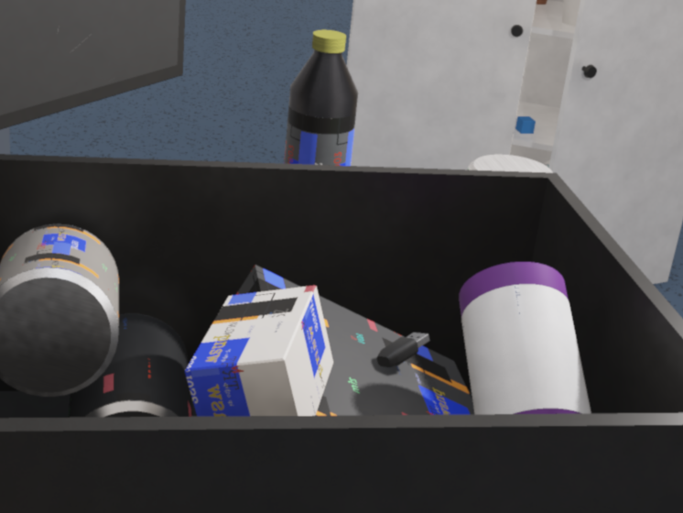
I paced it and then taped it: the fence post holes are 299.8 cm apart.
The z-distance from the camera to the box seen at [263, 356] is 52 cm.
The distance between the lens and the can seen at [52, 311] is 62.1 cm.
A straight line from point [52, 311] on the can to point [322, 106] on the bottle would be 47.4 cm long.
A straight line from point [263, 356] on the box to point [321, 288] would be 26.2 cm long.
